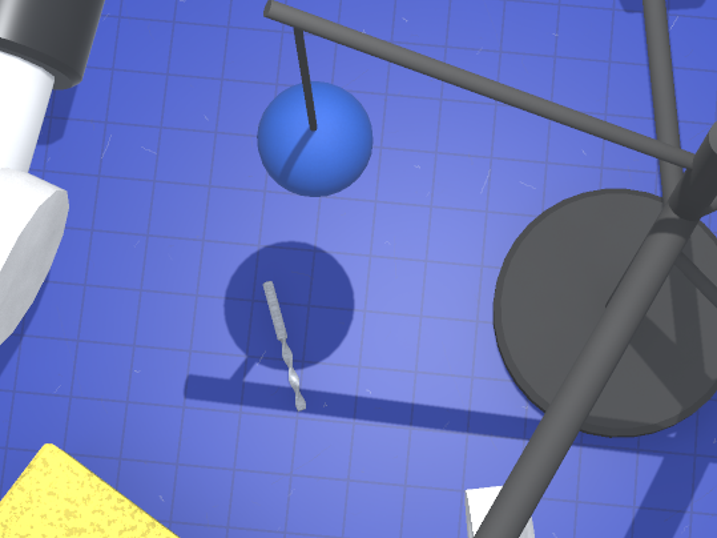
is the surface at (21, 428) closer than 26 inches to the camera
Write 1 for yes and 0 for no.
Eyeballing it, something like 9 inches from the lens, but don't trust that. 0
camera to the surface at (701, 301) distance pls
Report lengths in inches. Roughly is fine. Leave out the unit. 34
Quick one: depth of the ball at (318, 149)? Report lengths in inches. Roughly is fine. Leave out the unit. 27
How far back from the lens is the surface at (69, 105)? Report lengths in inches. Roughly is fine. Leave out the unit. 35
